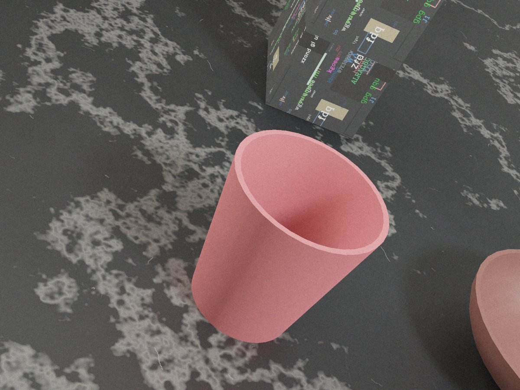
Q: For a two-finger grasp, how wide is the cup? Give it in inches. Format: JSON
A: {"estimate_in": 2.7}
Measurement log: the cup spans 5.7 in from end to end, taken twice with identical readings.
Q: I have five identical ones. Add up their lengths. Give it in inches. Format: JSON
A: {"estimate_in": 28.5}
